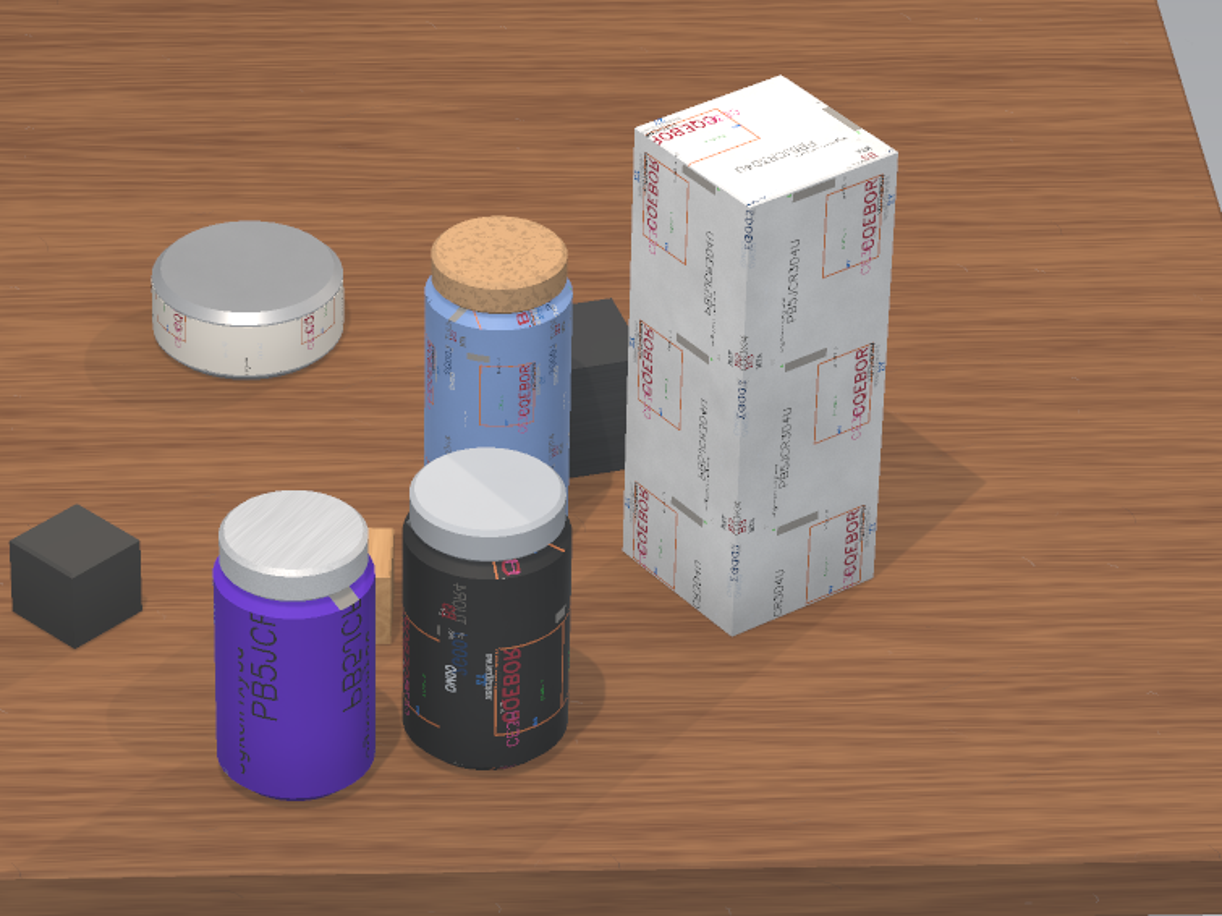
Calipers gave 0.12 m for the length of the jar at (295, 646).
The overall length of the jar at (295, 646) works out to 0.12 m.
